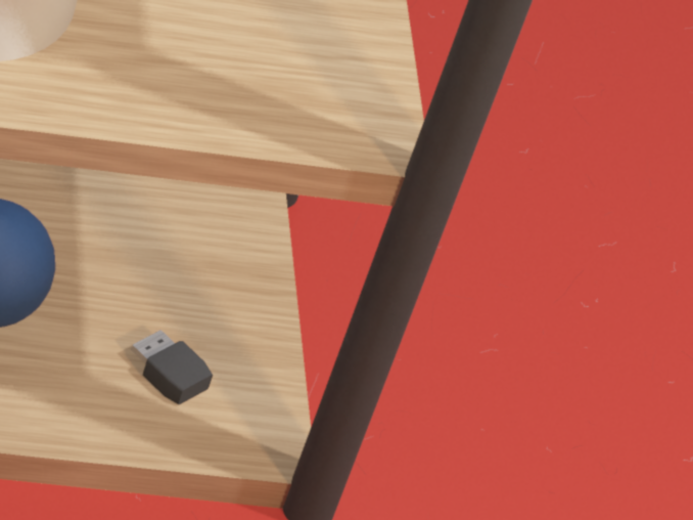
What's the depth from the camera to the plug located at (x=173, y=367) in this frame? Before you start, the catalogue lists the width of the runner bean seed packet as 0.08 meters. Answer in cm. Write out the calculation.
True size ≈ 1.9 cm
Edge pixels: (152, 384), (189, 347)
Apparent size = √((189 - 152)² + (384 - 347)²) = 52 px
Focal length ≈ 3700 px
Depth = focal length × true size / apparent size = 3700 × 1.9 / 52 = 135.2 cm
